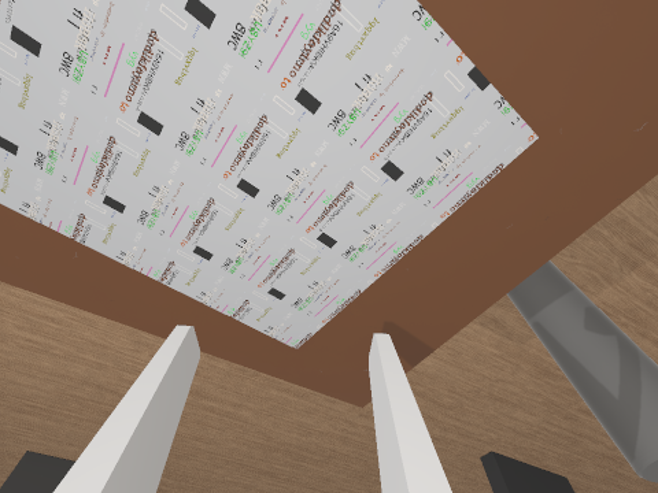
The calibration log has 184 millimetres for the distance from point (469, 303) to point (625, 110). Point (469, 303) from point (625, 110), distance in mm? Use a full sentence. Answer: The Euclidean distance from point (469, 303) to point (625, 110) measures 184 millimetres.
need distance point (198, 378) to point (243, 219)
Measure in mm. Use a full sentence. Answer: As the crow flies, point (198, 378) to point (243, 219) is 2454 millimetres.
